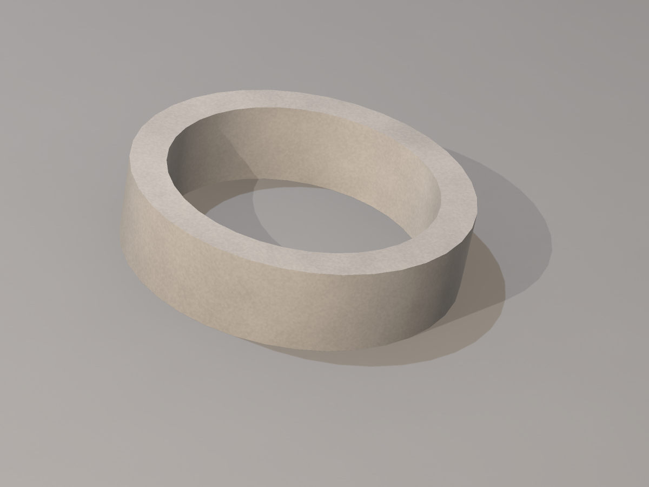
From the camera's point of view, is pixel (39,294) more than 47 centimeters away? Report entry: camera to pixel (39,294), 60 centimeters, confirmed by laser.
Yes
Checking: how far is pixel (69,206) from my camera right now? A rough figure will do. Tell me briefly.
64 centimeters from the camera.
